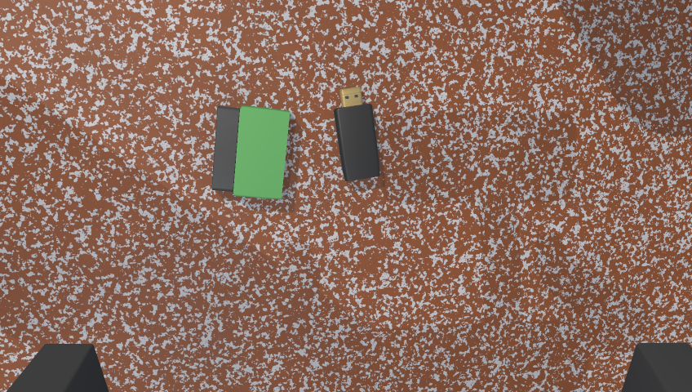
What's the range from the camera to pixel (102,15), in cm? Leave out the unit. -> 18.9
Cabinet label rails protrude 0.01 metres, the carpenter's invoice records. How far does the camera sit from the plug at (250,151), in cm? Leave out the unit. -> 19.9
